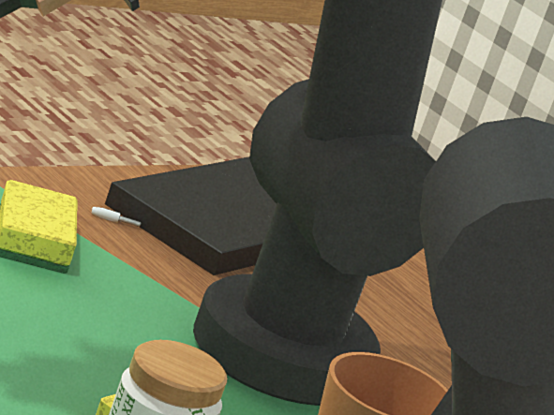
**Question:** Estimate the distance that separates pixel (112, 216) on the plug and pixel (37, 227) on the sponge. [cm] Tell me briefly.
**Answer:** Around 12.5 cm.

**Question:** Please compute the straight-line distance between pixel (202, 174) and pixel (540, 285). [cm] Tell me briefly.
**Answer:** Roughly 76 cm.

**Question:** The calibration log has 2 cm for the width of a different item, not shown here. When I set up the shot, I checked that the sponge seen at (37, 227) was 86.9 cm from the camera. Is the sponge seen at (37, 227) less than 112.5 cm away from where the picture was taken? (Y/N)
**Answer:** Y.

